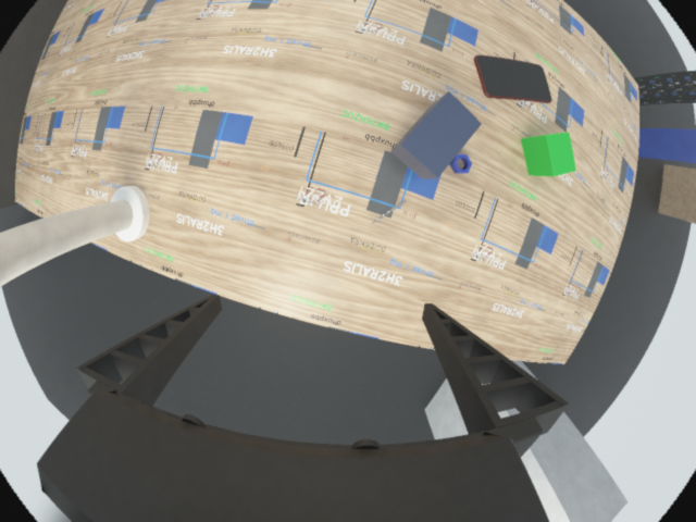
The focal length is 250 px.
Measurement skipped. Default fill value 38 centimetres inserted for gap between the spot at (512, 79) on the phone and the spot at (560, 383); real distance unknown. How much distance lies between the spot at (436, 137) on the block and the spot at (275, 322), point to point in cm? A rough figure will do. roughly 102 centimetres
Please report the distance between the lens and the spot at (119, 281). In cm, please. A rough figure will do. Around 99 centimetres.
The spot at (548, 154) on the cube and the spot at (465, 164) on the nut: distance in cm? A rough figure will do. I get 13 centimetres.
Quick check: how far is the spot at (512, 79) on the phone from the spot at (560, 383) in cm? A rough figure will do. approx 226 centimetres
